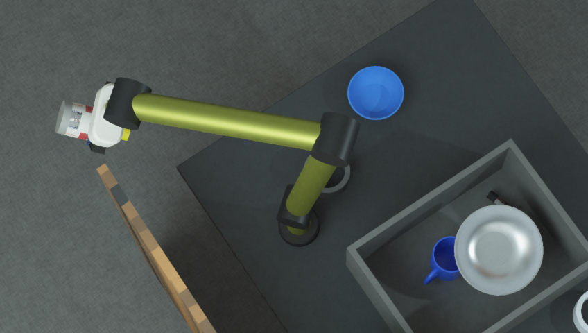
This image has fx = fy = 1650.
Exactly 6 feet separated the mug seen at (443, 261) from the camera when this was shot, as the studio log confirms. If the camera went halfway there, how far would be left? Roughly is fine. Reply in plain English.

Going by the figure you gave, it's 3 feet.

